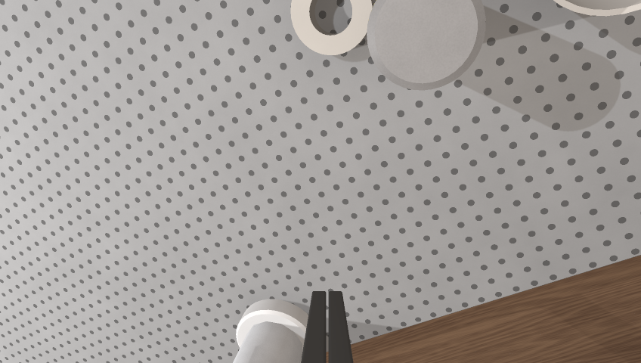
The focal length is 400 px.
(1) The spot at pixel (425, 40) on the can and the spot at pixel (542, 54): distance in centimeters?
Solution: Approximately 16.2 centimetres.
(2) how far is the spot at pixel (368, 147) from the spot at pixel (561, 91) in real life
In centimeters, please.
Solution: Approximately 15.1 centimetres.
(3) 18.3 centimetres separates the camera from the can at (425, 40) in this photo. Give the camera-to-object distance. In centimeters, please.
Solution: 18.3 centimetres.
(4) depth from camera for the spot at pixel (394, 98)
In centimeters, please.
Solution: Approximately 32.8 centimetres.
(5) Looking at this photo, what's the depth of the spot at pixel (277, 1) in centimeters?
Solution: Approximately 31.7 centimetres.
